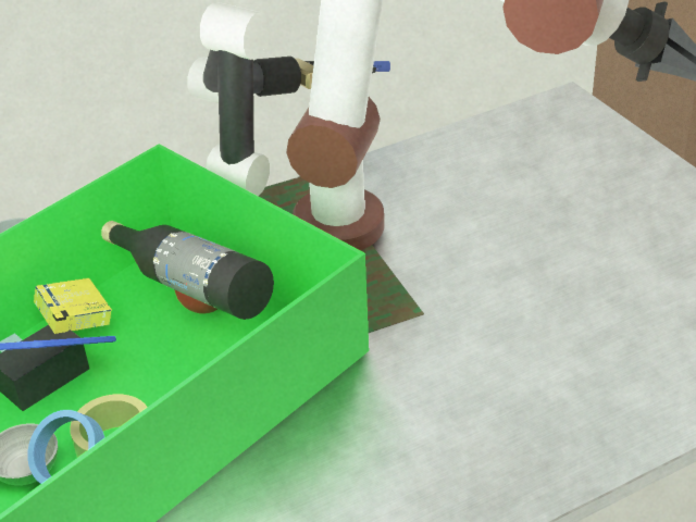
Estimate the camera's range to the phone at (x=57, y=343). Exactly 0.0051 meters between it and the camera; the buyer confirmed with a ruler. I think there's been a mix-up: it looks like 1.42 meters, not 0.0051 meters.
